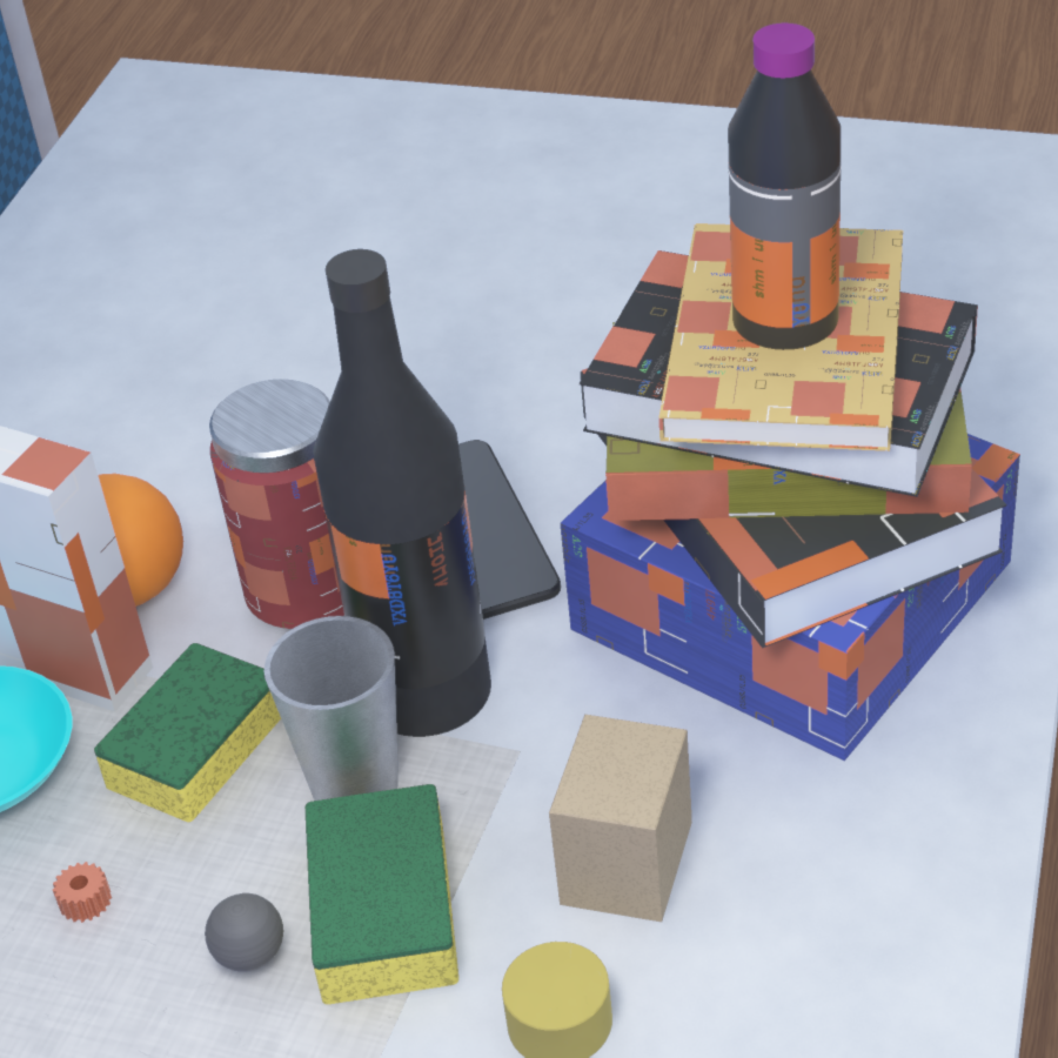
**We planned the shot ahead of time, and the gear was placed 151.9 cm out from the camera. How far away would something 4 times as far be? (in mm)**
6076

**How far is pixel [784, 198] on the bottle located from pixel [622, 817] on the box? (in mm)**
423

